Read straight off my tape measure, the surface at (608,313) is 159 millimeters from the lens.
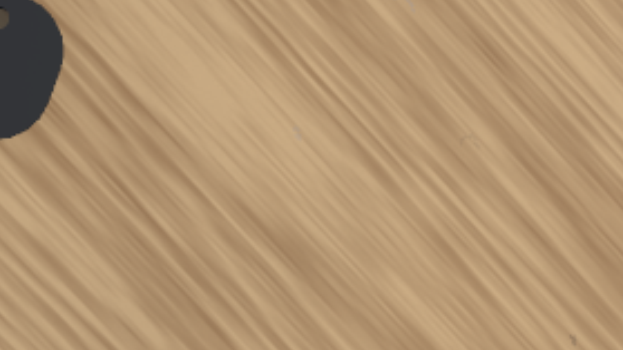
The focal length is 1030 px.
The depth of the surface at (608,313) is 159 millimeters.
